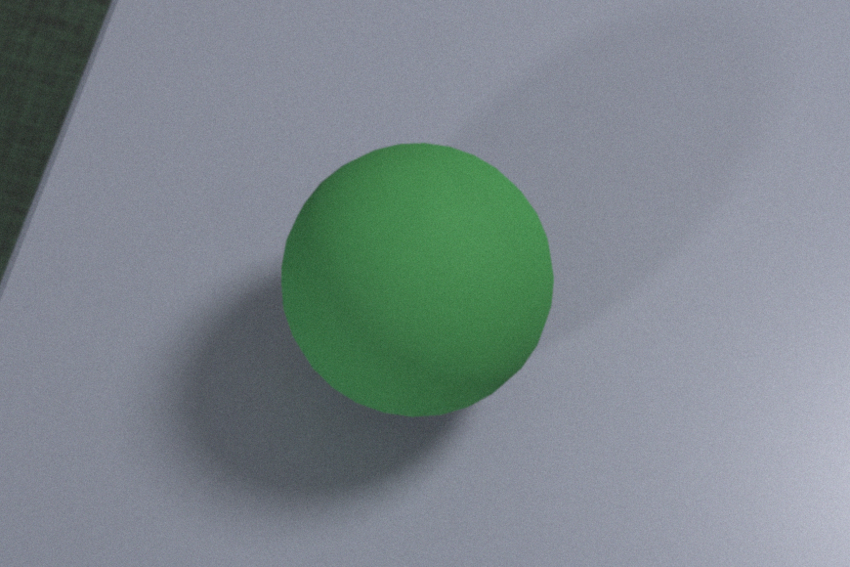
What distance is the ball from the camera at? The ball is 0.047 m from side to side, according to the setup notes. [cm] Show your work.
Real size = 4.7 cm (your figure)
Edge pixels: (320, 375), (512, 184)
Apparent size = sqrt((512 - 320)^2 + (375 - 184)^2) = 271 px
Focal length: about 1700 px
Distance from the camera = focal length * real size / apparent size = 1700 * 4.7 / 271 = 29.5 cm
